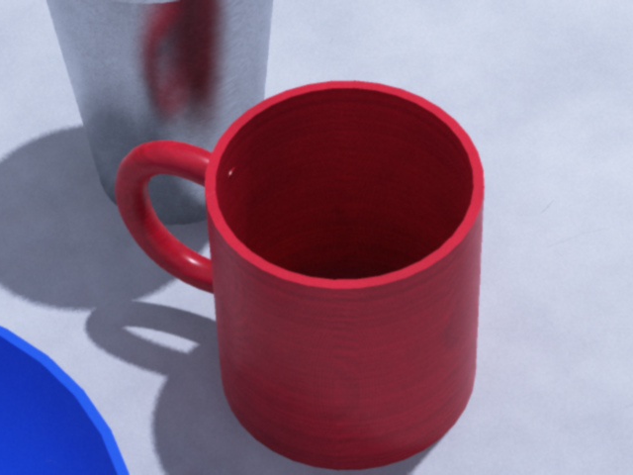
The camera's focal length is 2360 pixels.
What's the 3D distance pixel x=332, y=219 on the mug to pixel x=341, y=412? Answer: Going straight from pixel x=332, y=219 on the mug to pixel x=341, y=412 covers 75mm.
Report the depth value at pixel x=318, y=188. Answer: The range from the camera to pixel x=318, y=188 is 712mm.
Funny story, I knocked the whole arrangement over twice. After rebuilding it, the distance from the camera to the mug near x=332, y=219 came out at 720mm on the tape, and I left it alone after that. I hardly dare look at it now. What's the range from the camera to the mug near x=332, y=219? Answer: Along the camera's viewing axis, the mug near x=332, y=219 is 720mm out.
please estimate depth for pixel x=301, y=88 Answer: The camera is separated from pixel x=301, y=88 by 677mm.
